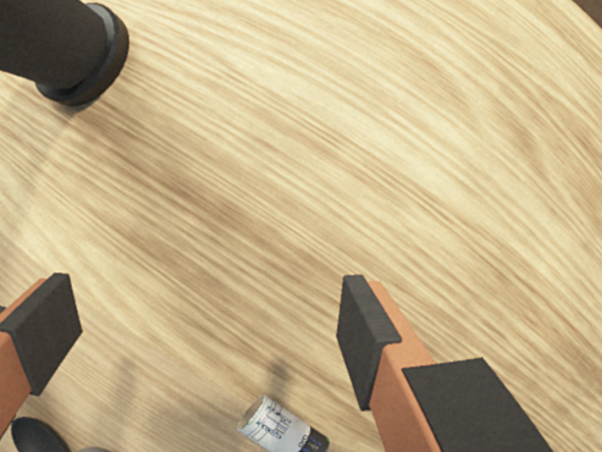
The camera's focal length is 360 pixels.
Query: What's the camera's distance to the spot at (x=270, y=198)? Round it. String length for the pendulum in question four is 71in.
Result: Roughly 10in
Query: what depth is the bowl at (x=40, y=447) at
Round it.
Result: Roughly 10in
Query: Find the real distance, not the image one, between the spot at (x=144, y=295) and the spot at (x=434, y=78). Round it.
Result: Roughly 10in
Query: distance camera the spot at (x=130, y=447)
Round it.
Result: Roughly 10in
